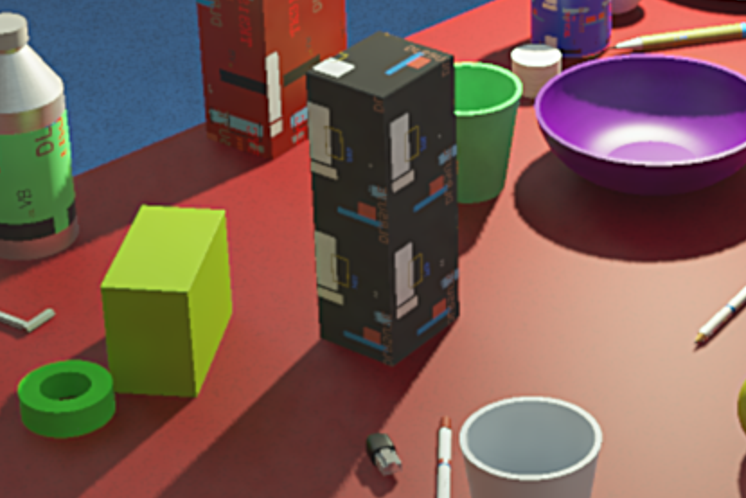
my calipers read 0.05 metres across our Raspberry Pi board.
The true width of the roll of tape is 0.06 metres.
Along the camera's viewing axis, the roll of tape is 1.48 metres out.
